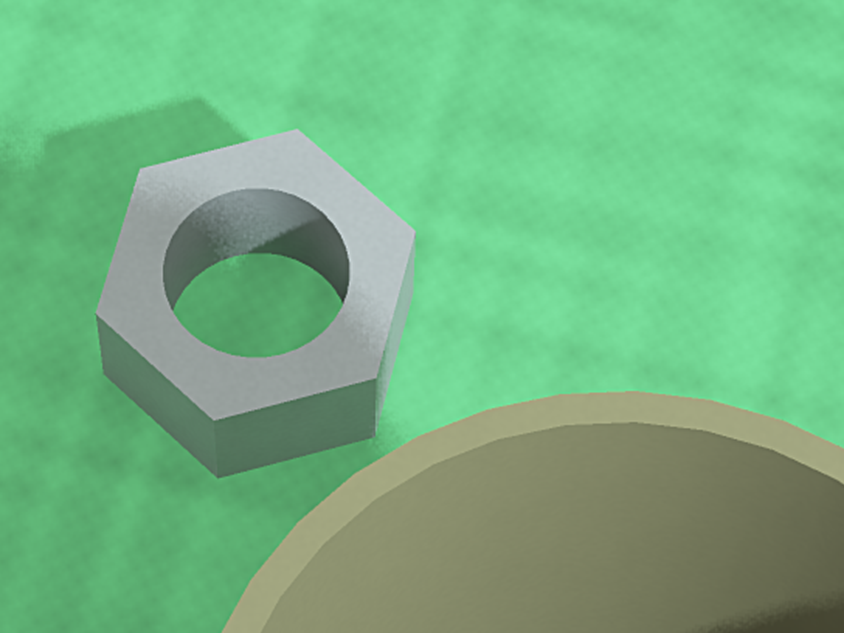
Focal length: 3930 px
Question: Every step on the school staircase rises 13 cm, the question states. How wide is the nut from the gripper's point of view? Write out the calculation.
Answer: Depth ≈ 43.8 cm
Opposite edges: (99, 343), (413, 264)
Apparent span = √((413 - 99)² + (343 - 264)²) = 324 px
Physical span = depth × apparent span / focal length = 43.8 × 324 / 3930 = 3.6 cm
